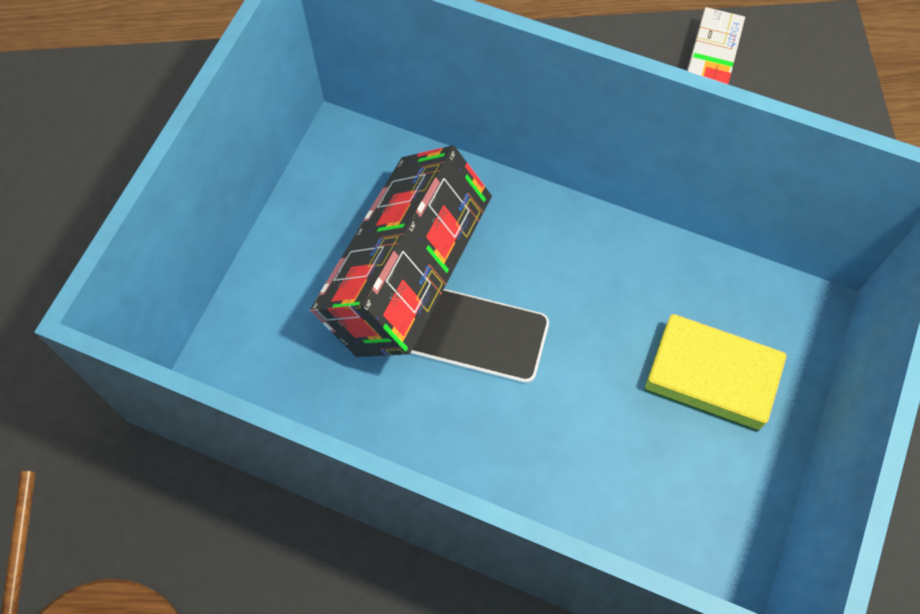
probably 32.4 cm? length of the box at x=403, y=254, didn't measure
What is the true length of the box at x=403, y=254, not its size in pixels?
20.8 cm
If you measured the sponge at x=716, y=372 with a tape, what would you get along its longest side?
11 cm
